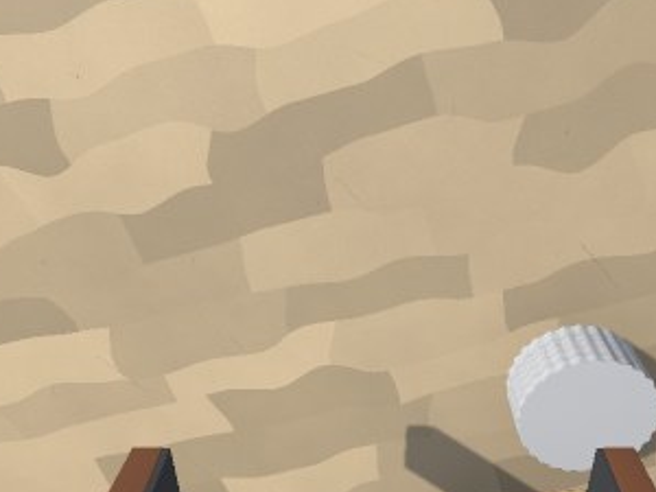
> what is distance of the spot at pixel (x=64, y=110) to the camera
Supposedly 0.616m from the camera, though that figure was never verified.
~0.165m
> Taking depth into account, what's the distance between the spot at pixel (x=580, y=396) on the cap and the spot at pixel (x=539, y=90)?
~0.087m
